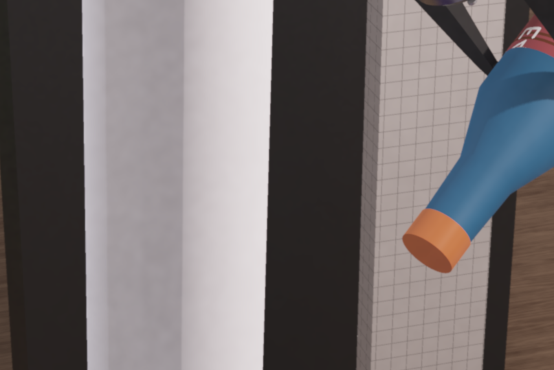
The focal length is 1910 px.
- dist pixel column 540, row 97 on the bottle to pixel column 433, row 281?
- 47.8 inches
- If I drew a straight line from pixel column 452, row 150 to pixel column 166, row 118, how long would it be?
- 57 inches
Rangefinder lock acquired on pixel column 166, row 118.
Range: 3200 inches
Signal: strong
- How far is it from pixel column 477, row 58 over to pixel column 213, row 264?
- 14 inches
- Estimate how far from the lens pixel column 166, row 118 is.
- 3200 inches can't be right. It looks like about 26.6 inches.
